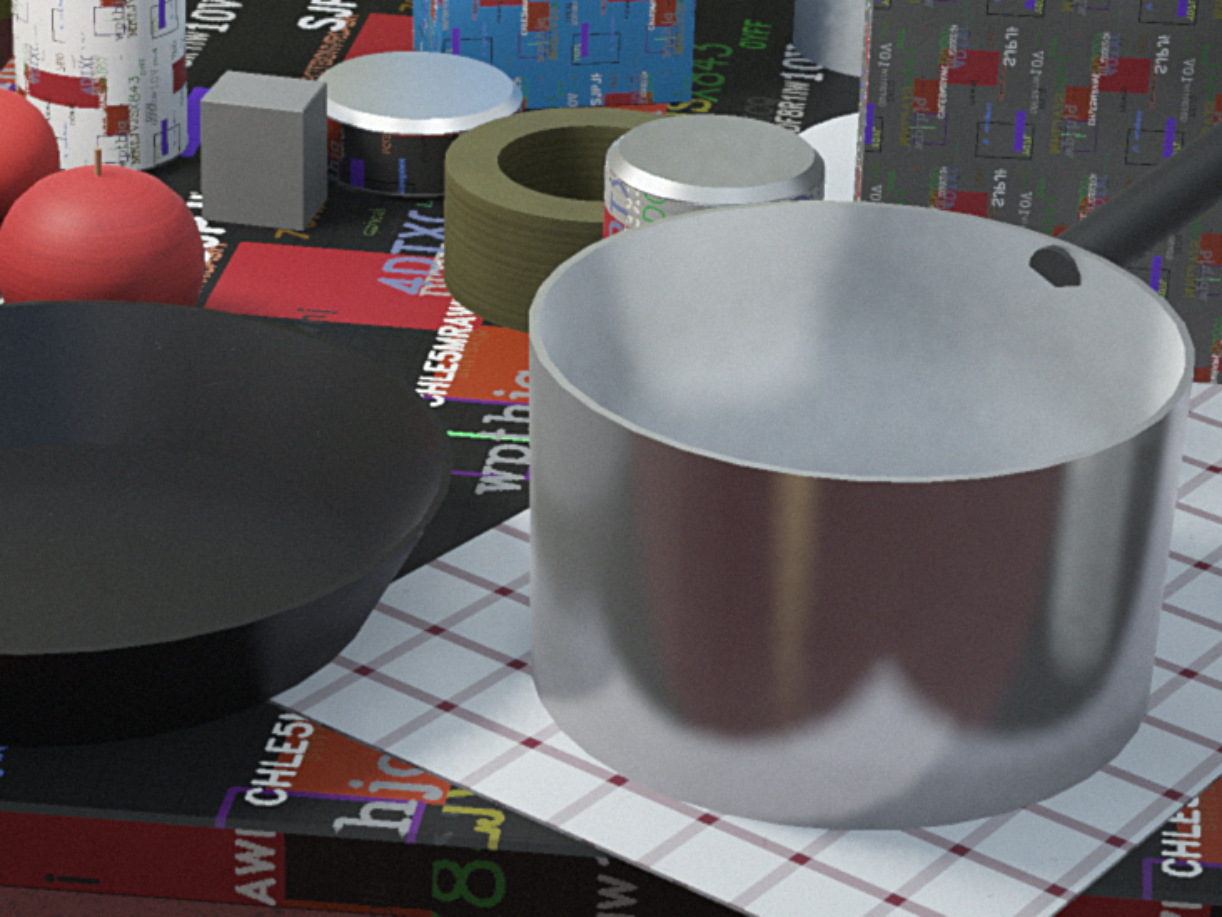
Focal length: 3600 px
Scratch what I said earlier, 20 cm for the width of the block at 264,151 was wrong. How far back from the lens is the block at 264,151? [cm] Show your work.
True size ~ 4.7 cm
Opposite edges: (201, 151), (326, 151)
Apparent size = 326 - 201 = 125 px
Distance from the camera = focal length * true size / apparent size = 3600 * 4.7 / 125 = 135.4 cm
